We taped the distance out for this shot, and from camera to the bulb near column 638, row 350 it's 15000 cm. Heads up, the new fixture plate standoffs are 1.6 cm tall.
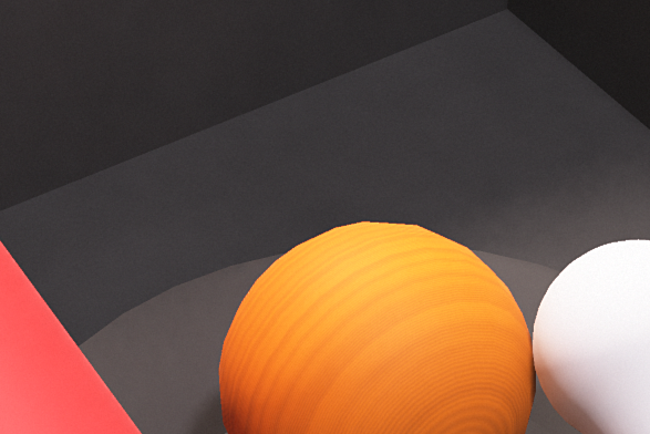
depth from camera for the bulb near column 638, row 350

I think there's been a mix-up: it looks like 84.2 cm, not 15000 cm.

